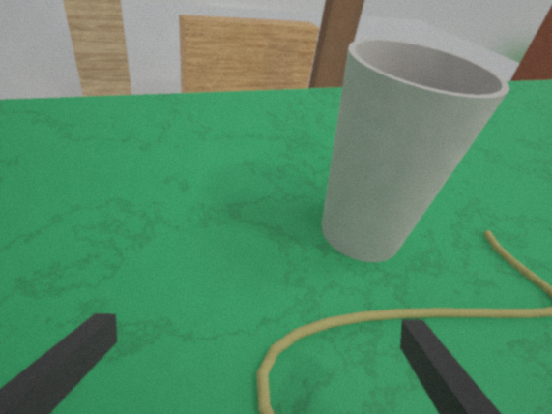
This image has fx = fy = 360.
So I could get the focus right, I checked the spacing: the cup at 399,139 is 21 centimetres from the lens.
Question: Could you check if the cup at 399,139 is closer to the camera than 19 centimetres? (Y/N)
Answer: N

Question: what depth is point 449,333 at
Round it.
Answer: That's 24 centimetres.

